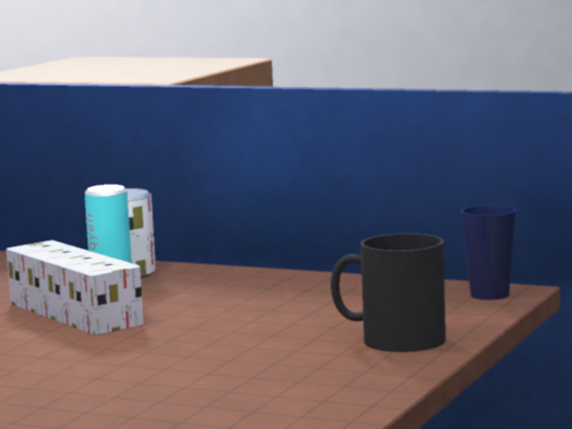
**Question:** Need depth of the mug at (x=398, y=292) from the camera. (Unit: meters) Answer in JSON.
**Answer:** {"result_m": 1.81}

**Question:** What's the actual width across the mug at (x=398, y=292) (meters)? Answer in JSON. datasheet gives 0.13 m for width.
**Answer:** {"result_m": 0.13}

